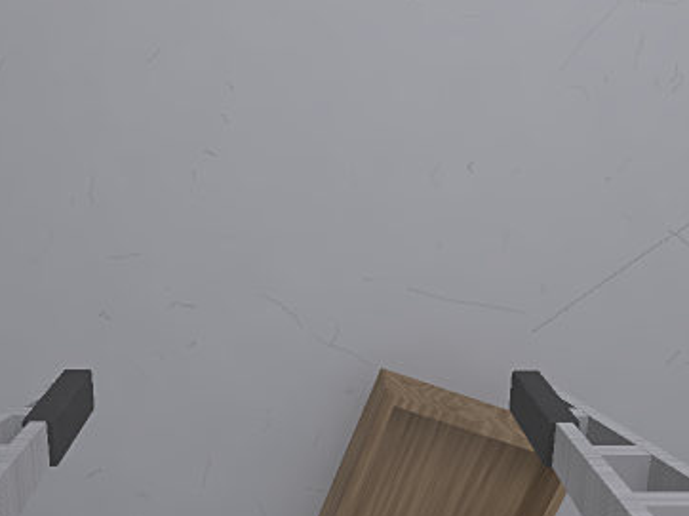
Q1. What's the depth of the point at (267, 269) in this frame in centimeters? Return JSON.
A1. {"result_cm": 26.7}

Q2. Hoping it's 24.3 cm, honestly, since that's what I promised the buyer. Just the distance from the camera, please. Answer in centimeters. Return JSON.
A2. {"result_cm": 26.7}

